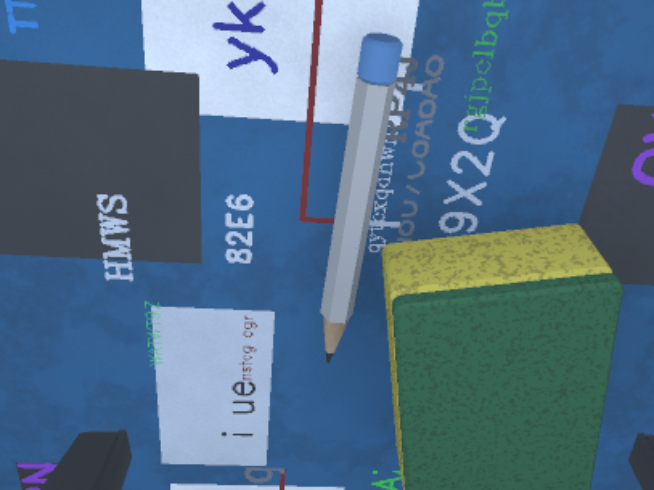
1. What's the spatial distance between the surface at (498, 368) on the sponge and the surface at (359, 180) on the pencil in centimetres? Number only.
6.8
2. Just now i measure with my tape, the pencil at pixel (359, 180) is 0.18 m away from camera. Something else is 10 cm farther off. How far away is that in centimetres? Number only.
28
